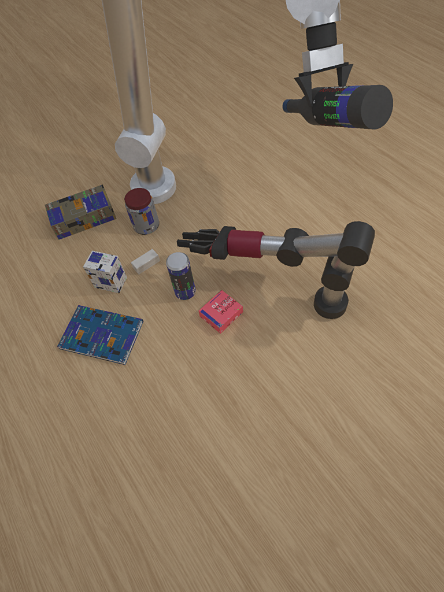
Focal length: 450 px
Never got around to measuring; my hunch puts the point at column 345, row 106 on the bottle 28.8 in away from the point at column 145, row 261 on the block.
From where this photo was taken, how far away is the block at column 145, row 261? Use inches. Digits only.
46
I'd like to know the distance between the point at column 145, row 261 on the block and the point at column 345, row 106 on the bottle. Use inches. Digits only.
23.5
